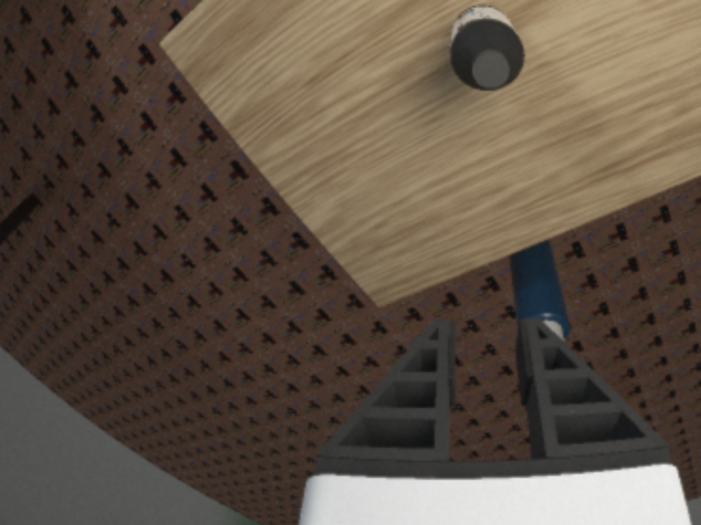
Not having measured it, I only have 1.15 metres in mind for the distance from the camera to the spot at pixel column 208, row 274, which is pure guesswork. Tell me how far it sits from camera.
Approximately 2.014 metres

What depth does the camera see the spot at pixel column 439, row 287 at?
Approximately 1.811 metres

